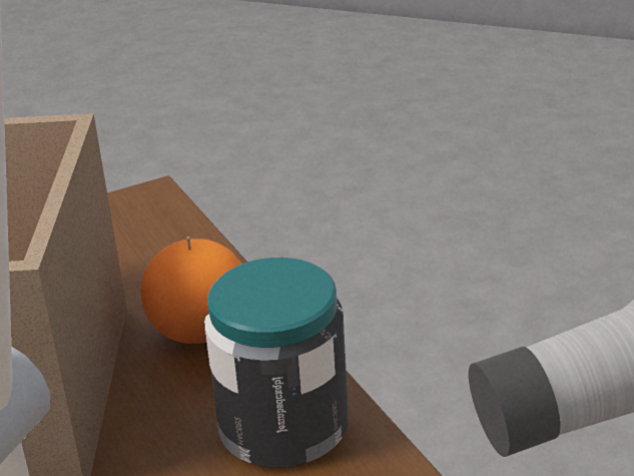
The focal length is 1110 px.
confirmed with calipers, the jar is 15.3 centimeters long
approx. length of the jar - 15.3 centimeters
